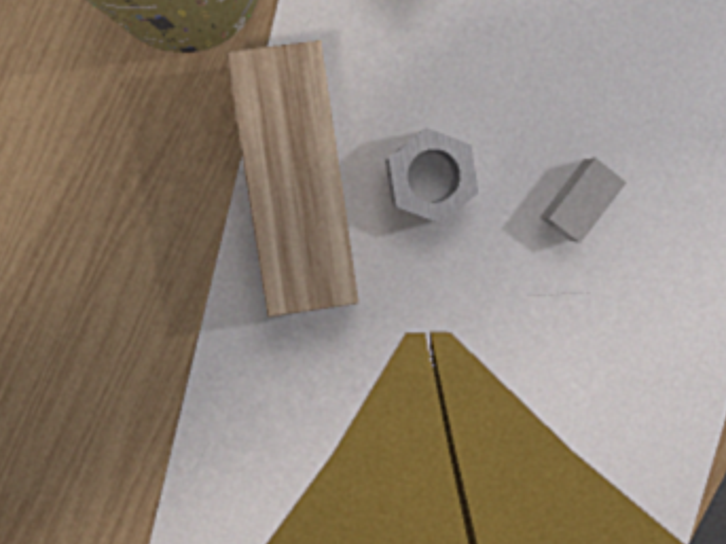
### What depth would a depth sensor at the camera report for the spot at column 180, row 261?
32.3 centimetres.

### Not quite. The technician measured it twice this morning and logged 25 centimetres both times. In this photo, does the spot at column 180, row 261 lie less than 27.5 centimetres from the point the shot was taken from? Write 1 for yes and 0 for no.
1

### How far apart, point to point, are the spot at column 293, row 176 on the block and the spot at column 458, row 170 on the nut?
5.9 centimetres.

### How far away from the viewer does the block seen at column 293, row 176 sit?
22.2 centimetres.

